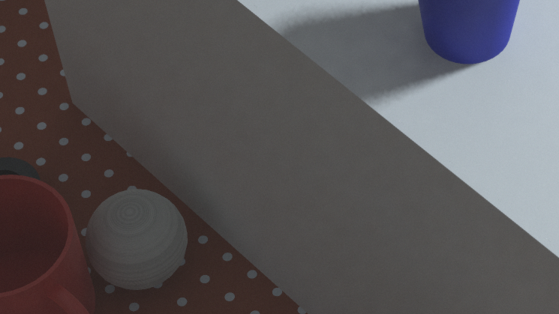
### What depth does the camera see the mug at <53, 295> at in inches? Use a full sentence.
The camera is separated from the mug at <53, 295> by 39.9in.

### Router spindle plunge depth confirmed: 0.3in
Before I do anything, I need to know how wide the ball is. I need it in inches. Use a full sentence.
The width across the ball works out to 2.6in.

